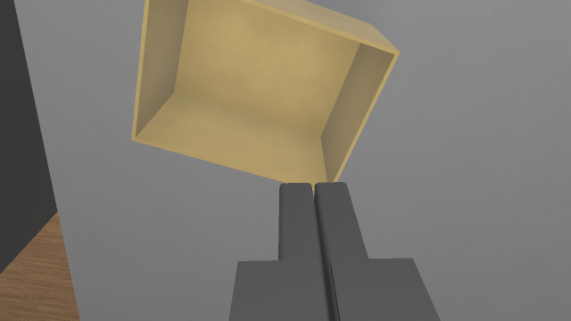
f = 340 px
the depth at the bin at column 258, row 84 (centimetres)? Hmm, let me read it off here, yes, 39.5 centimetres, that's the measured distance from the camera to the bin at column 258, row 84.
39.5 cm
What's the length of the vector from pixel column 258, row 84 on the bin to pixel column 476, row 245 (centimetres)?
~41 cm
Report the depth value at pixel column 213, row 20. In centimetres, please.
~36 cm
